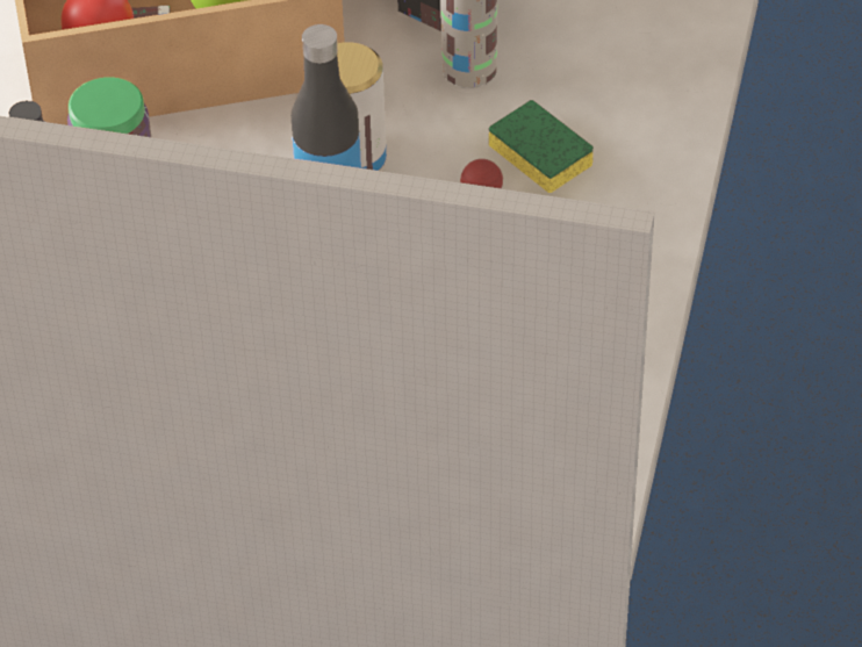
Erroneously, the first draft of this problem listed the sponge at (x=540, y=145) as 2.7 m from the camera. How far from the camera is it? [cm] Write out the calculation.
Actual size ≈ 9.1 cm
Endpoints: (504, 117), (577, 175)
Size in the image = √((577 − 504)² + (175 − 117)²) = 93 px
Focal length ≈ 2800 px
Distance = focal length × actual size ÷ size in the image = 2800 × 9.1 ÷ 93 = 274.0 cm
